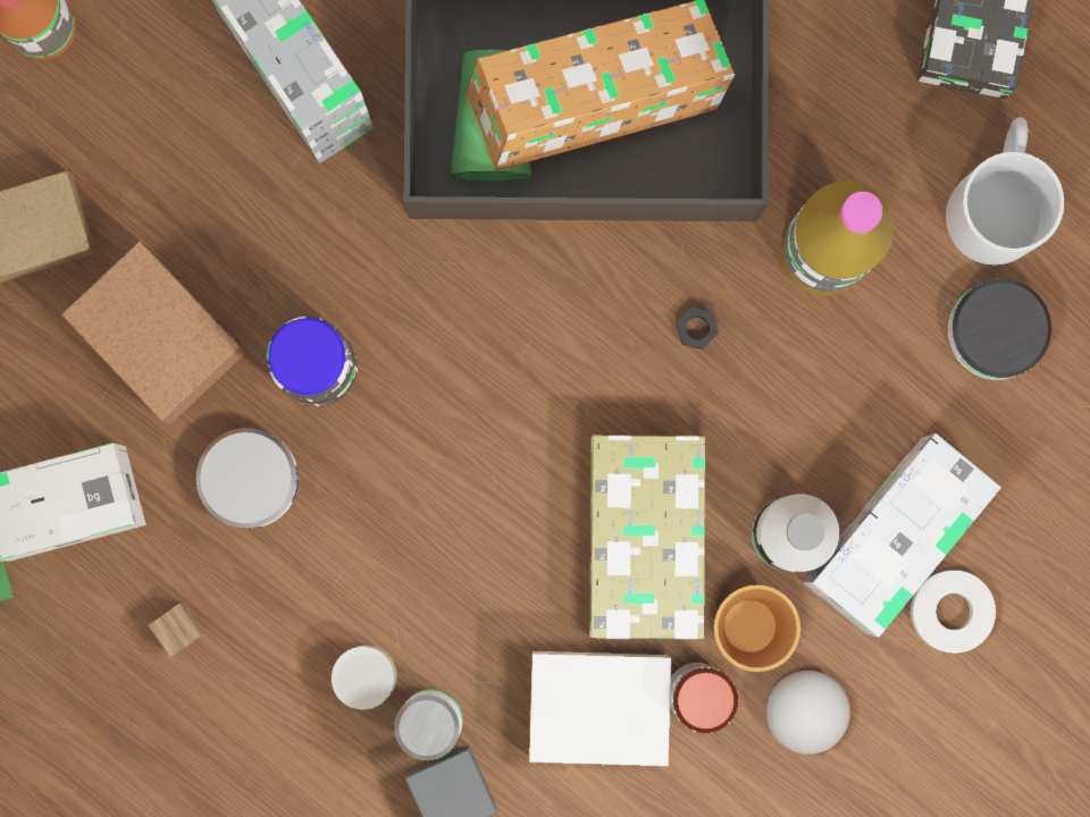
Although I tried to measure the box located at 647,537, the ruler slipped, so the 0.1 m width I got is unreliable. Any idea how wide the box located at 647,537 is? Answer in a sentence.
The width across the box located at 647,537 works out to 0.09 m.
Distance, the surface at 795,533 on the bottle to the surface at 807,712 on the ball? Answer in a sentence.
Taking depth into account, the surface at 795,533 on the bottle and the surface at 807,712 on the ball are 0.18 m apart.
